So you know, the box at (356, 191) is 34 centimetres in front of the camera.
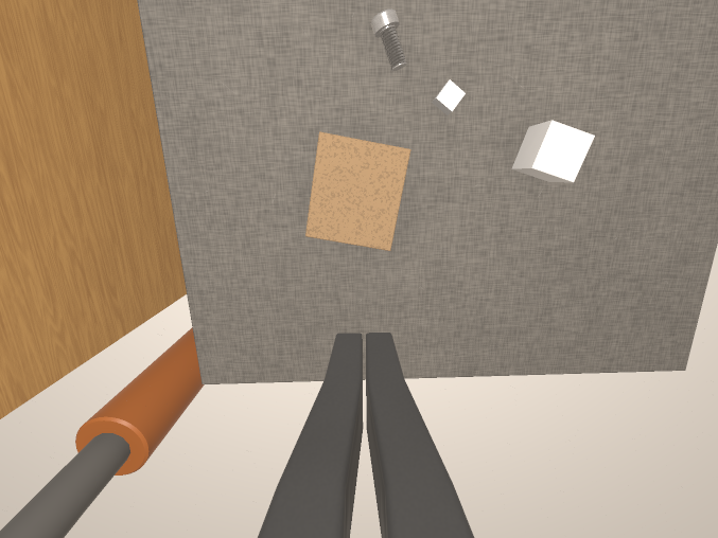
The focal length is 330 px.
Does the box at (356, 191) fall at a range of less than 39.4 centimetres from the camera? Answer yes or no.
yes
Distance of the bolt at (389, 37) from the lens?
The camera is 30.8 centimetres from the bolt at (389, 37).
